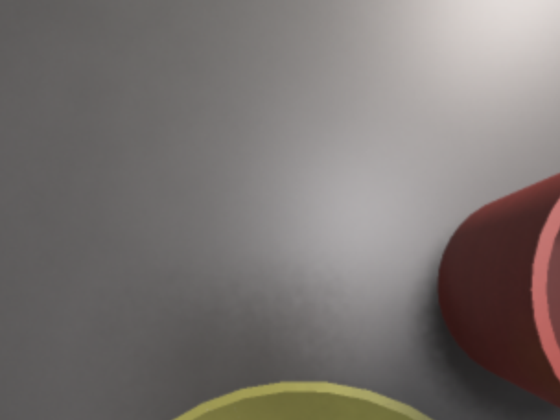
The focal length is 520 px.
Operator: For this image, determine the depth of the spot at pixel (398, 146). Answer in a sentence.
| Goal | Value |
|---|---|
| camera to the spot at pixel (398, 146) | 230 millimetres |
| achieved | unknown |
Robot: The camera is 198 millimetres from the spot at pixel (398, 146).
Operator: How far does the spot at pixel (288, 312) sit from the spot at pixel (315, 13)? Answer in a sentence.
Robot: That's roughly 116 millimetres.
